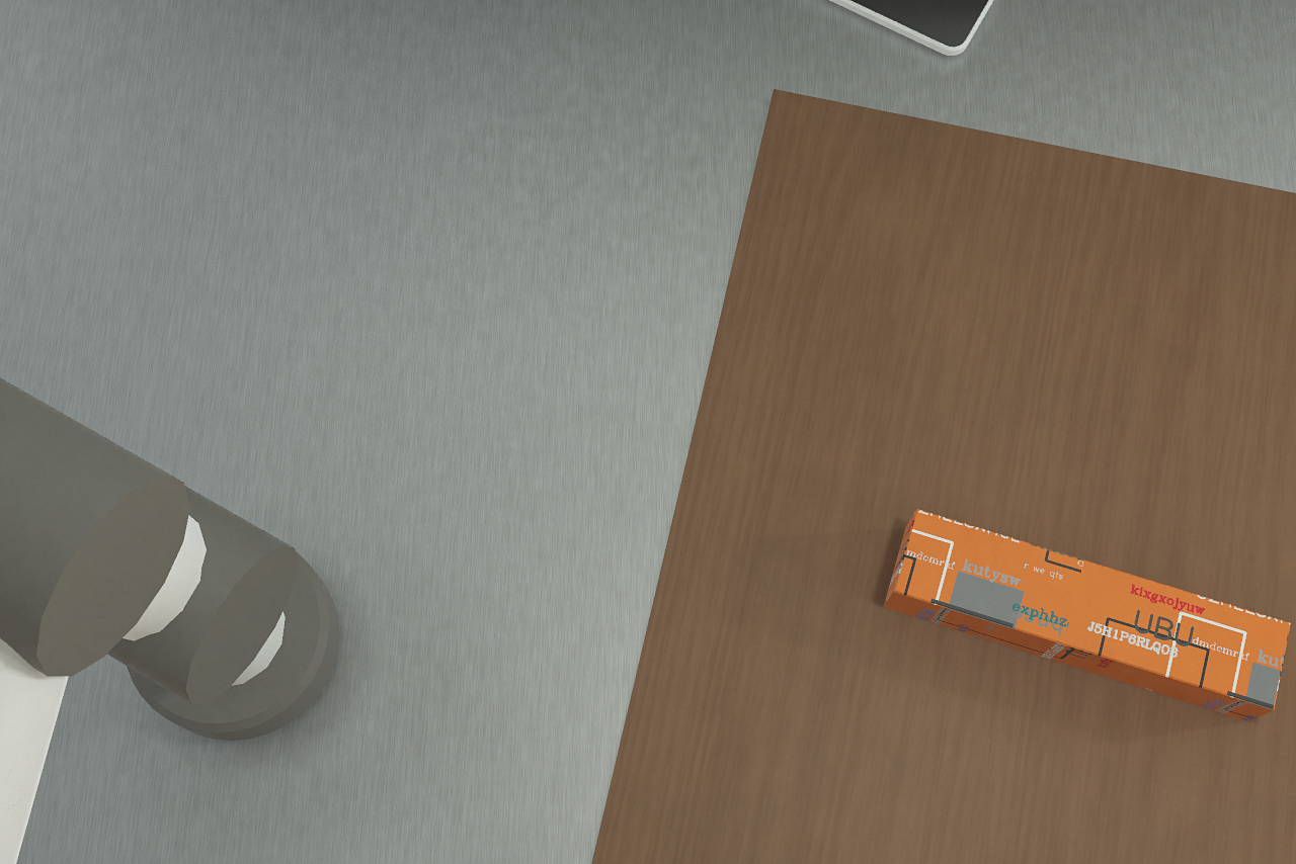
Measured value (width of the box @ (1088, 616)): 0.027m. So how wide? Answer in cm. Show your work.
Actual size = 2.7 cm (as stated)
No estimate is needed, so the answer is 2.7 cm.
